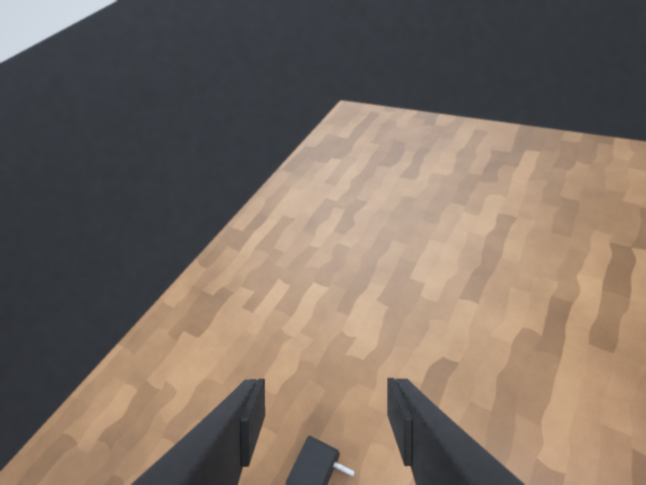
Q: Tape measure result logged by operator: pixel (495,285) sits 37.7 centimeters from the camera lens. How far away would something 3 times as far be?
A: 113.1 centimeters
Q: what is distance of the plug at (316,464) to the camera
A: roughly 29.2 centimeters
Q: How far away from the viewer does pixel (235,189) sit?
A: roughly 176.7 centimeters
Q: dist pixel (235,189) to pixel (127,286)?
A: roughly 59.3 centimeters
